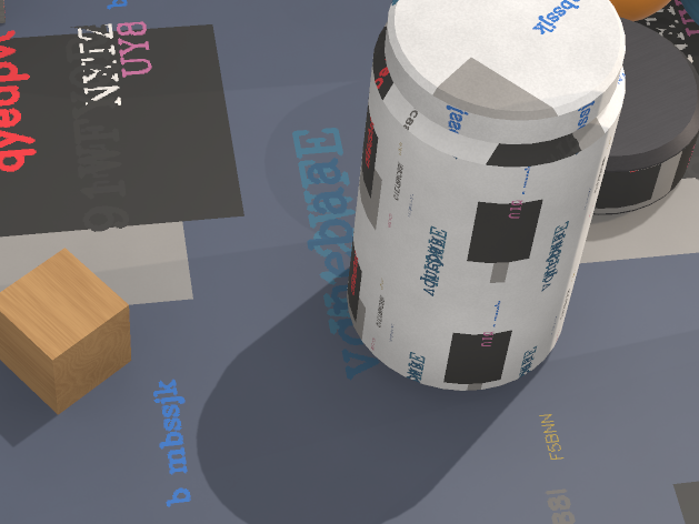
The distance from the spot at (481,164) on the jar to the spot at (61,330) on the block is 0.17 m.
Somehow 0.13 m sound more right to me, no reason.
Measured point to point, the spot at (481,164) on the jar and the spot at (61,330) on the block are 0.17 m apart.
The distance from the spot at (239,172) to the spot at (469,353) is 0.14 m.
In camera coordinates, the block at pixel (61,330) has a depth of 0.65 m.
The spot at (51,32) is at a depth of 0.78 m.
